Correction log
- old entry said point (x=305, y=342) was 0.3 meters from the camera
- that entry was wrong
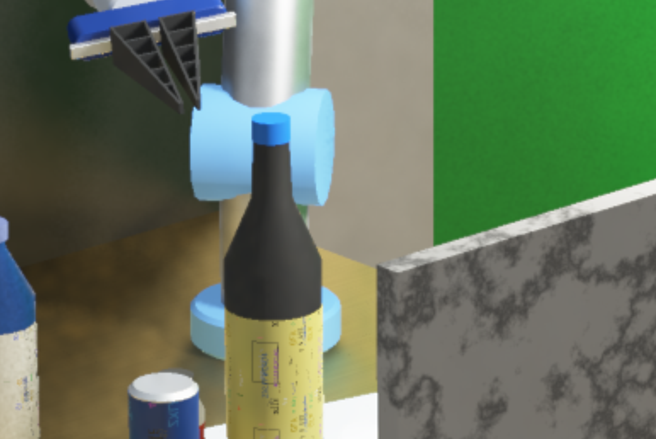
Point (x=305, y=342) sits 3.6 meters from the camera.
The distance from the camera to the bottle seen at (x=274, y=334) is 3.6 meters.
